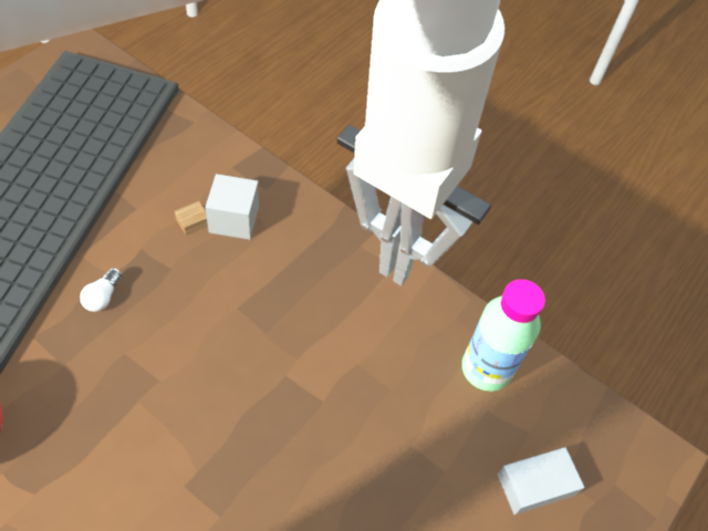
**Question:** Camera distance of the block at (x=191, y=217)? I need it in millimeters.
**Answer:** 707 millimetres

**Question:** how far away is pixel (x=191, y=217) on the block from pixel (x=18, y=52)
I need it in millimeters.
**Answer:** 1480 millimetres

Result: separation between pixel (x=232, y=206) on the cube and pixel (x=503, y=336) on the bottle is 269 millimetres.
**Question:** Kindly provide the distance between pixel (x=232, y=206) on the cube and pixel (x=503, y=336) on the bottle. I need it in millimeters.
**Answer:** 269 millimetres

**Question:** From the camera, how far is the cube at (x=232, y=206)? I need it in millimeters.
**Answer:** 686 millimetres

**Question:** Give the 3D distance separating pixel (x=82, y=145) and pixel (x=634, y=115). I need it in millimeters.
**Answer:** 1595 millimetres

